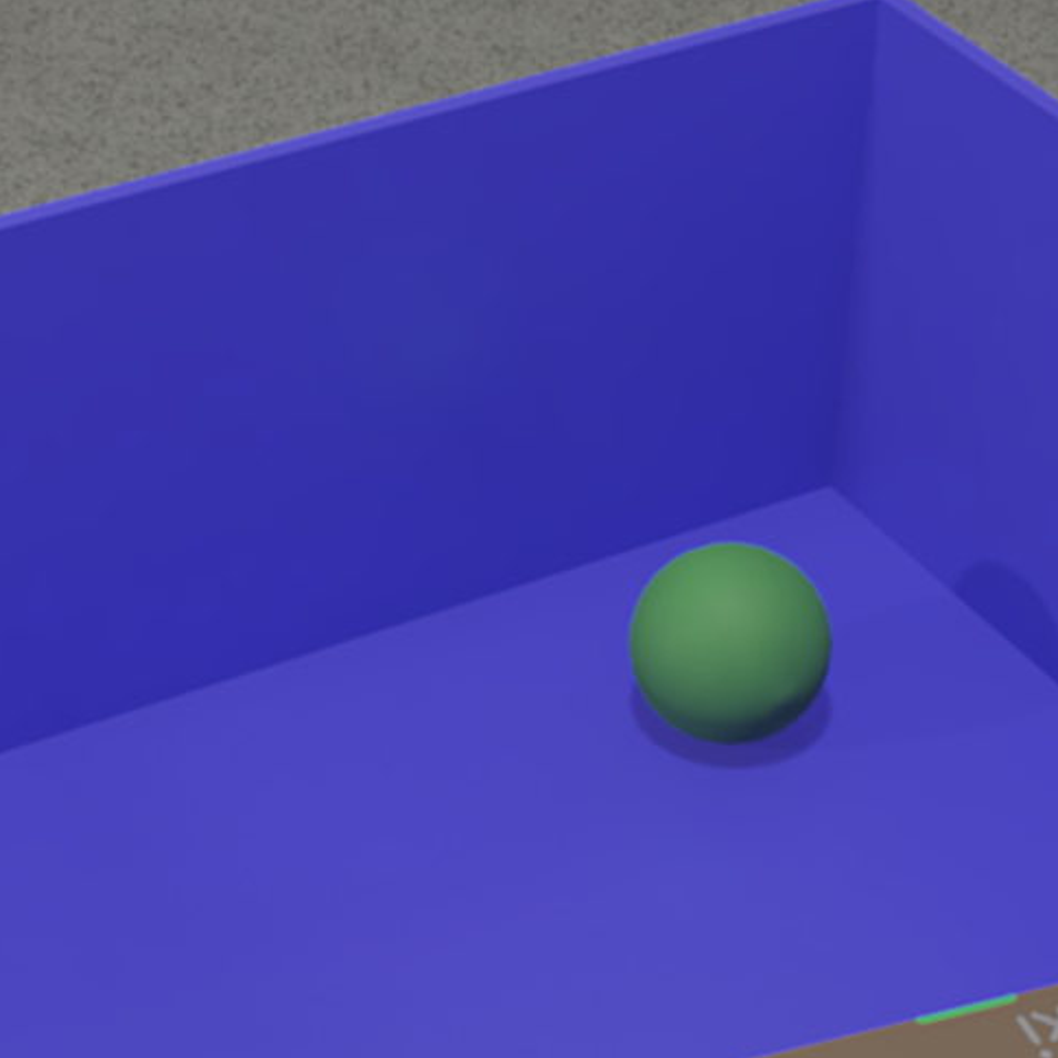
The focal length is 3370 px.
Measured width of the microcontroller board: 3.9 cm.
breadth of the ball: 5.5 cm
